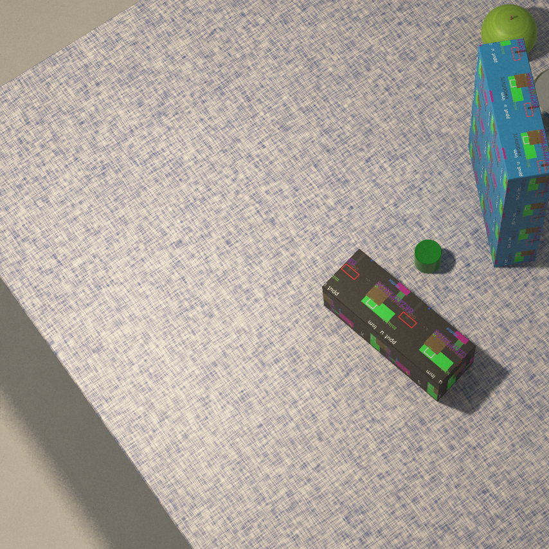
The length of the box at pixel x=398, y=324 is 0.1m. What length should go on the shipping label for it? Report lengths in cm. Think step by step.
Physical size = 10.0 cm (as stated)
No estimate is needed, so the answer is 10.0 cm.
